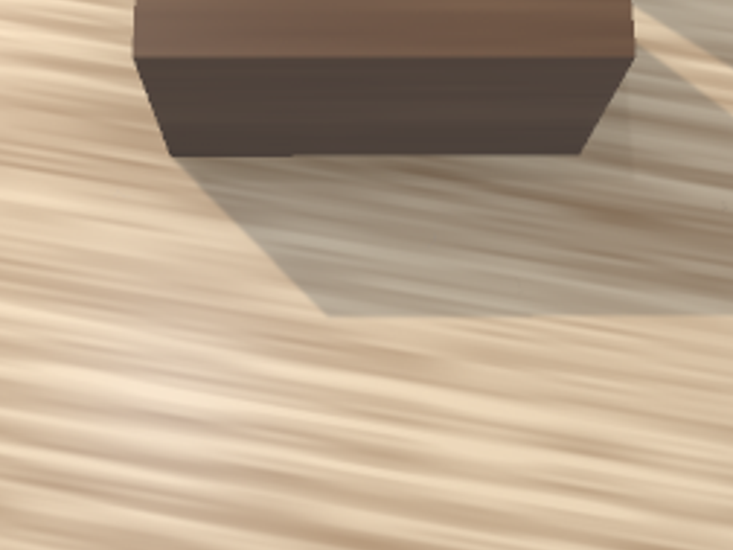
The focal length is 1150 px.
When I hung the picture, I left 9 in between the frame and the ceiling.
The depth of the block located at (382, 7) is 7.9 in.
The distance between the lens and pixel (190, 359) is 9.1 in.
